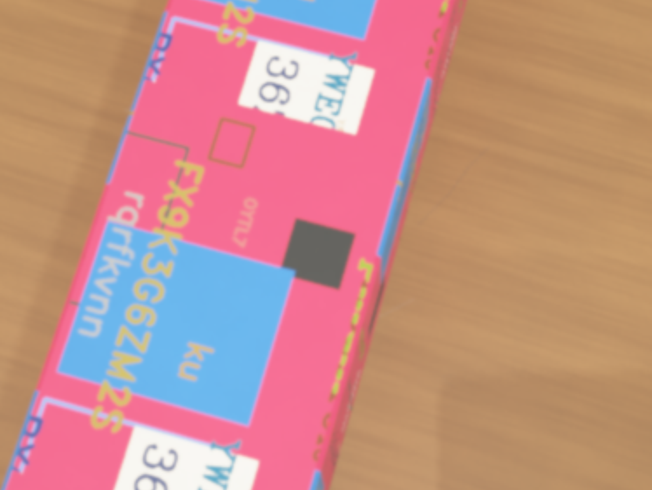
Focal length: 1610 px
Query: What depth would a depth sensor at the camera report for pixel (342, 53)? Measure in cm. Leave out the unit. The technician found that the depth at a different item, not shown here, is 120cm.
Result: 25.5
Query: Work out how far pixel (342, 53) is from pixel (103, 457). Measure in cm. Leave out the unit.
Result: 7.3
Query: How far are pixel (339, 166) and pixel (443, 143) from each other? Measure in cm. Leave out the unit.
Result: 4.3
